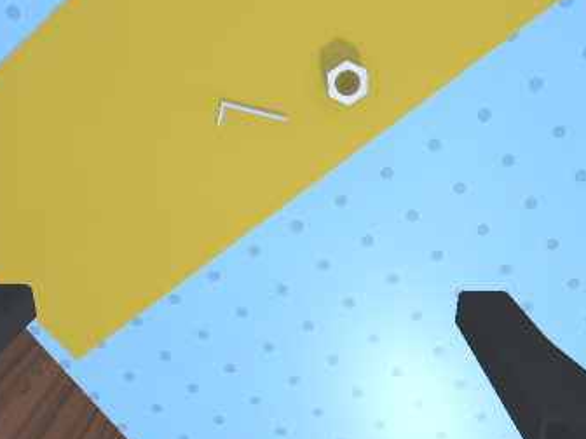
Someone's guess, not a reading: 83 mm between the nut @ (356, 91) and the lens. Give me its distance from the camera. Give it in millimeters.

Maybe 294 mm.

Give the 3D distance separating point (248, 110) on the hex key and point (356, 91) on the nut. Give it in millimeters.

76 mm

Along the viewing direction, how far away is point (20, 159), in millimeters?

I'd estimate 323 mm.

